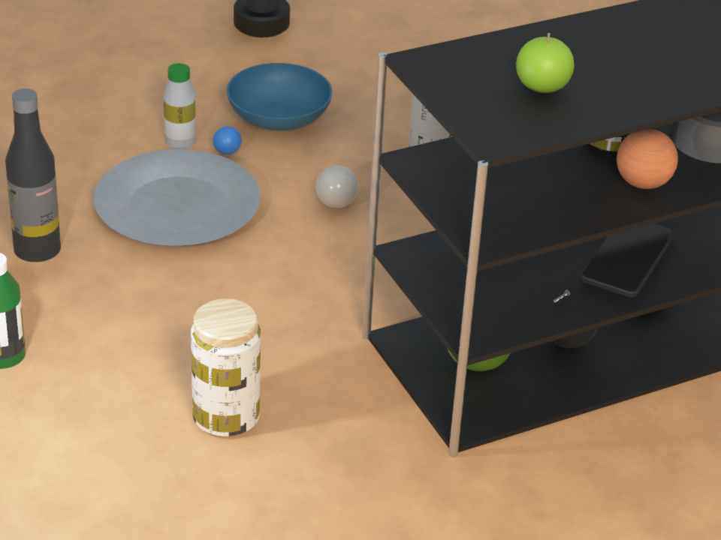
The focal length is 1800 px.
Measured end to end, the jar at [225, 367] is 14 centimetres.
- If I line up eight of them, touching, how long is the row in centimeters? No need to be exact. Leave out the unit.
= 112
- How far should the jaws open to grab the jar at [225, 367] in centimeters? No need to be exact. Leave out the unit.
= 7
